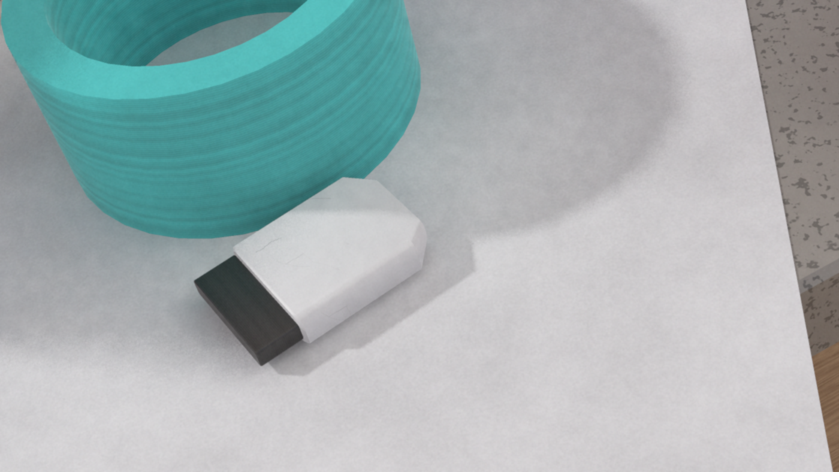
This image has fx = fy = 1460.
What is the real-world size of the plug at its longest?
~0.051 metres.
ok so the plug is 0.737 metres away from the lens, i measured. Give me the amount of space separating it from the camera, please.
0.737 metres.
